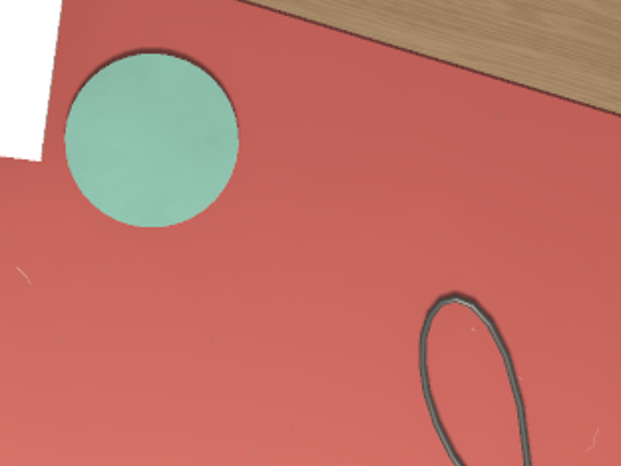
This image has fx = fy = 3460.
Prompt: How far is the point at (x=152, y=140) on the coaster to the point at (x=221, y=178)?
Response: about 0.04 metres

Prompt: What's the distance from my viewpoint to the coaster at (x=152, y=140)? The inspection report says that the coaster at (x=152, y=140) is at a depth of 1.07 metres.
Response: 1.07 metres

